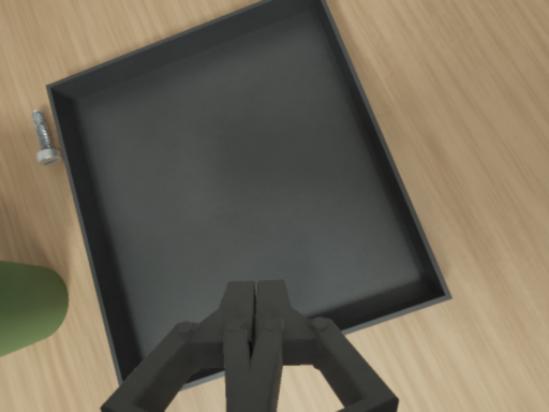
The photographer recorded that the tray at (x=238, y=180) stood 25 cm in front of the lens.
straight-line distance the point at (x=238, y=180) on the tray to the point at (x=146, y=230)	7 cm
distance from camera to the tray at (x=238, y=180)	25 cm
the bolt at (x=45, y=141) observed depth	26 cm
